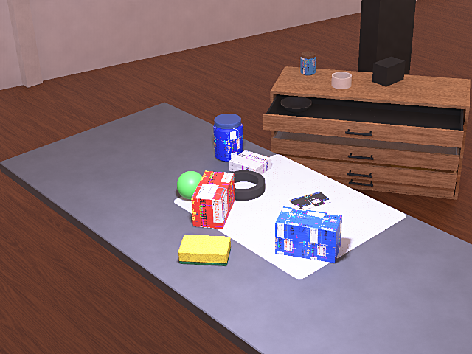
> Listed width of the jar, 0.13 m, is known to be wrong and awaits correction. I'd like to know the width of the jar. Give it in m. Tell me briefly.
roughly 0.07 m
